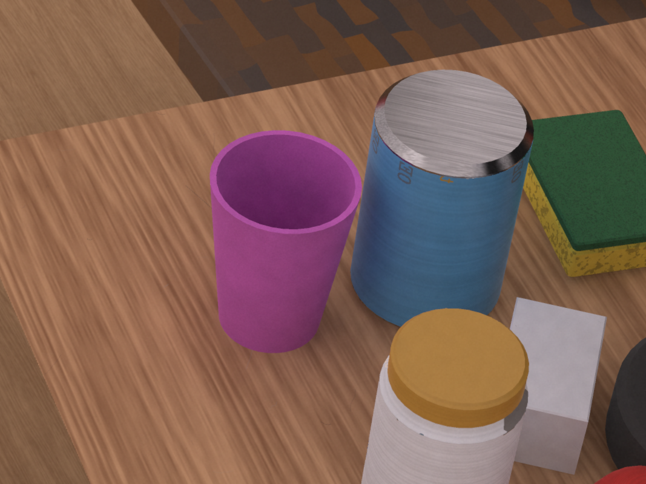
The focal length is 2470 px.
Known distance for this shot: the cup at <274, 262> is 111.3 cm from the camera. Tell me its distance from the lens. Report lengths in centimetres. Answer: It's 111.3 cm, as stated.
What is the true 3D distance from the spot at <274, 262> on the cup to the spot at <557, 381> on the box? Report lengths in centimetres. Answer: It comes to 13.9 cm.
